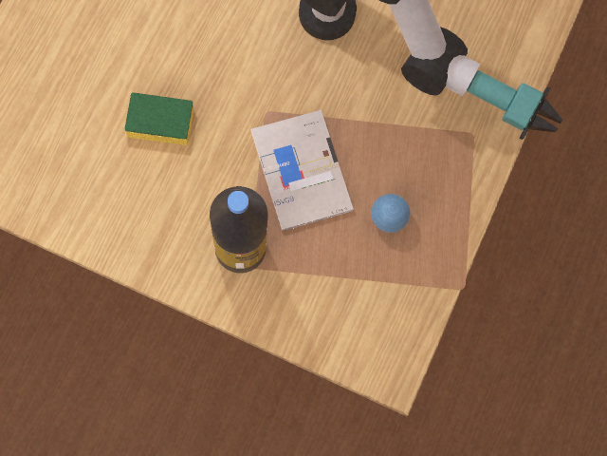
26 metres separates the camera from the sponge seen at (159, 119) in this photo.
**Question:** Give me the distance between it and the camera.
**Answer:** It looks closer to 1.82 metres, so I'd double-check that 26 metres.

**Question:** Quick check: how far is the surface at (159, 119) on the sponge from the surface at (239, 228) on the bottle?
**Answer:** about 0.36 metres

